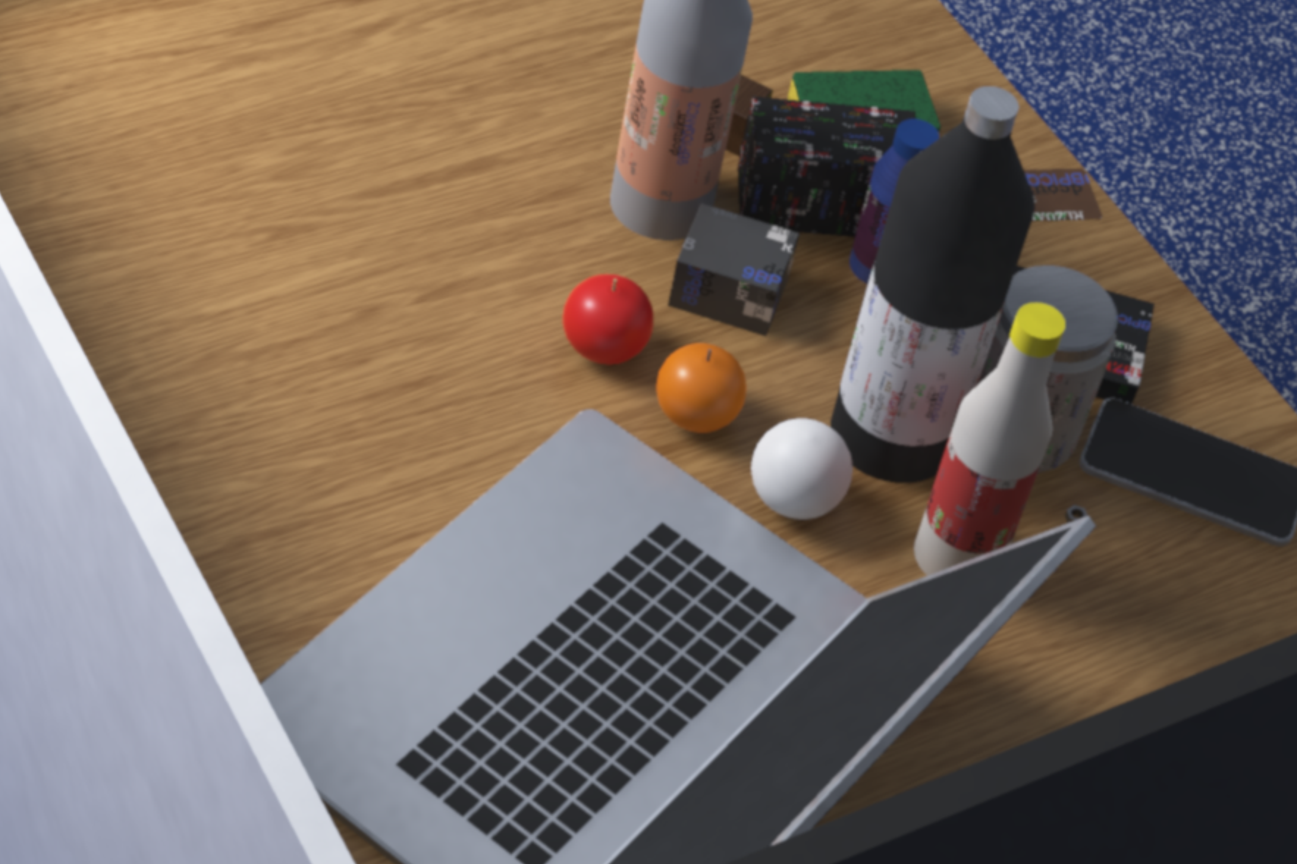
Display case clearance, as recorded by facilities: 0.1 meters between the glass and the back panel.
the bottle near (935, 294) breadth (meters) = 0.09
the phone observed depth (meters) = 1.91
